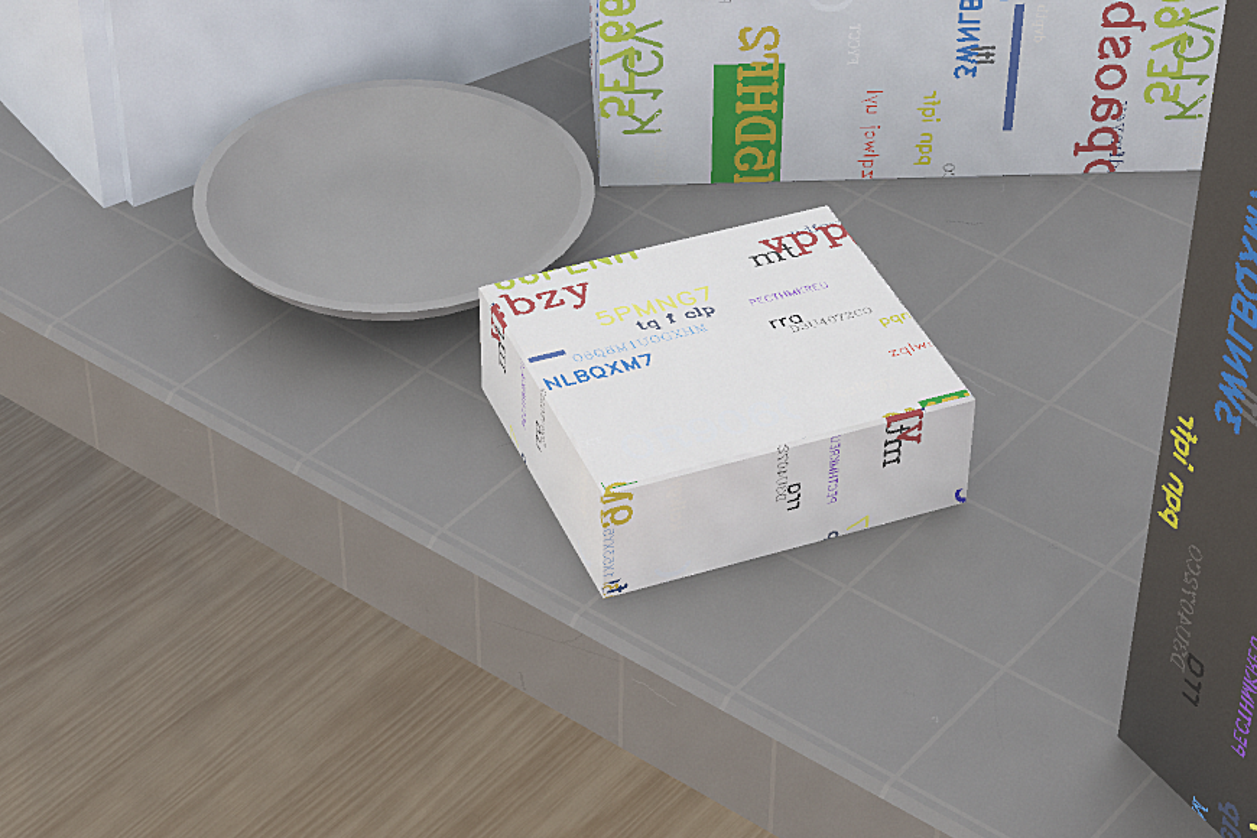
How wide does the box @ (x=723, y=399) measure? Roughly 0.088 m.
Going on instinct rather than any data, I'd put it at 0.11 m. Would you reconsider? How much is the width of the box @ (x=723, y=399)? Roughly 0.088 m.
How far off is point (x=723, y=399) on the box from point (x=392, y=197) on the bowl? Roughly 0.13 m.
